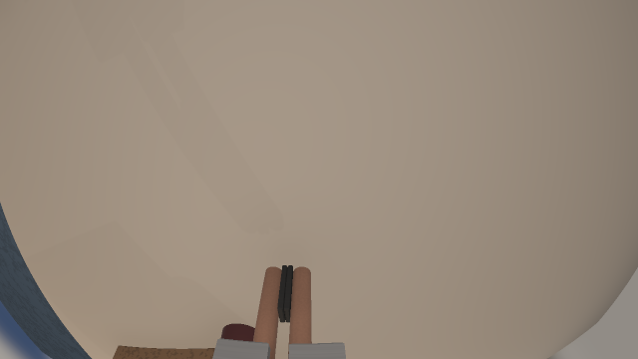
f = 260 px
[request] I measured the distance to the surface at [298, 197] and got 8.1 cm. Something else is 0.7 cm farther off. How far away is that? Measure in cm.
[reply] That would be 8.8 cm.
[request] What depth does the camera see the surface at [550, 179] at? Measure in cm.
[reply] The camera is 8.8 cm from the surface at [550, 179].
